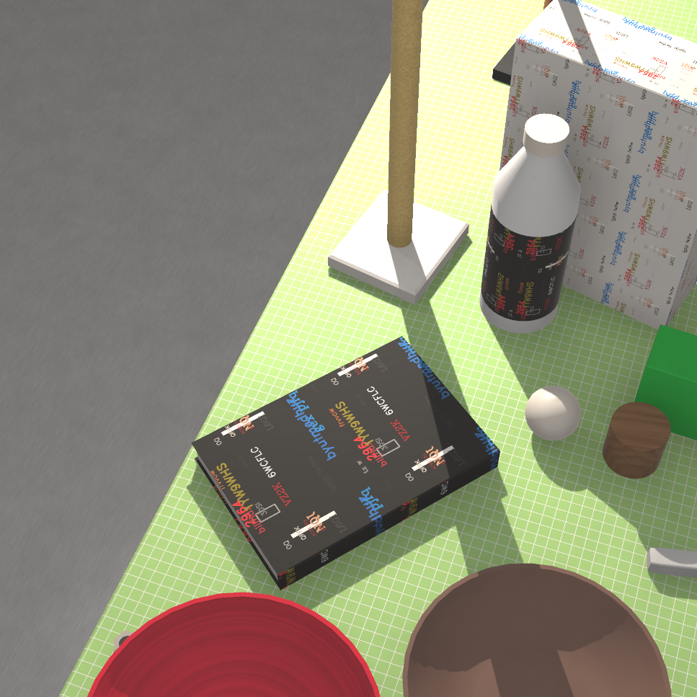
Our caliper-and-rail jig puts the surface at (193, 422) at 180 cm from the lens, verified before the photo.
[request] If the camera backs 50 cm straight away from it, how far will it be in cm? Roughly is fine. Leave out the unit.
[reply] 230
